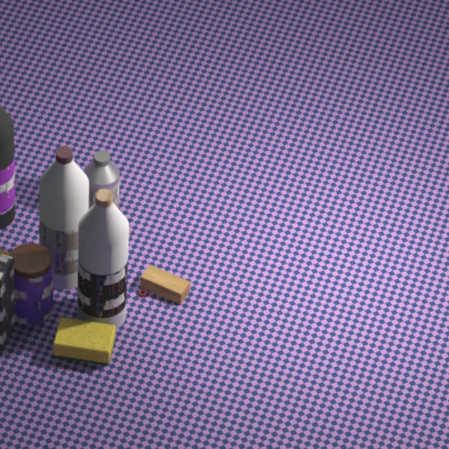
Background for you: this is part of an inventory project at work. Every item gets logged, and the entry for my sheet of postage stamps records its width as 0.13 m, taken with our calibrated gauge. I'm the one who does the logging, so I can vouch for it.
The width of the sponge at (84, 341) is 0.07 m.
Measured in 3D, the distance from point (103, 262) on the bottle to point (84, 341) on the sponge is 0.16 m.
